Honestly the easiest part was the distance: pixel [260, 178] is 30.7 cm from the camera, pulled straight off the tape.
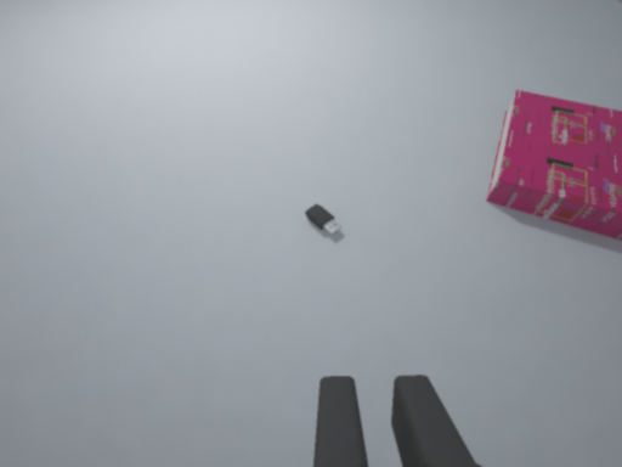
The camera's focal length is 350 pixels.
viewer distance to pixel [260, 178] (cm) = 30.7
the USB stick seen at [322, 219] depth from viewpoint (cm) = 26.8
